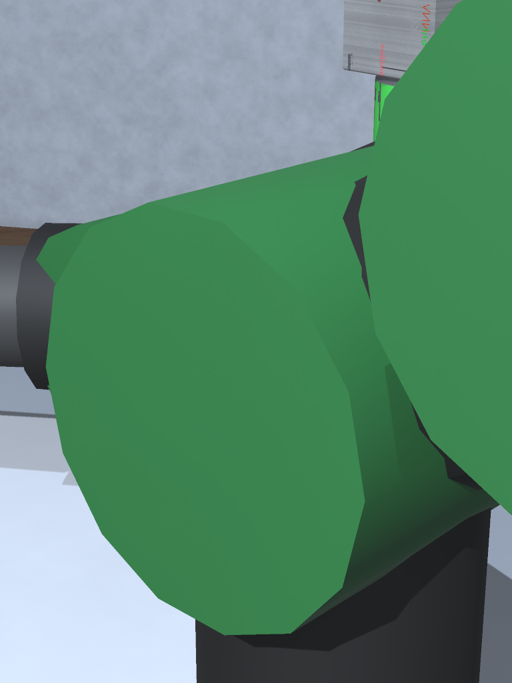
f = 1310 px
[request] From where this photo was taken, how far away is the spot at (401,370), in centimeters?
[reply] 24.7
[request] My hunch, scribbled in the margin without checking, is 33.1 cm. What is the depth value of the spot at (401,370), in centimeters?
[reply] 24.7
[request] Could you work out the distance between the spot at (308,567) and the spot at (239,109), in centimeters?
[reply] 326.5
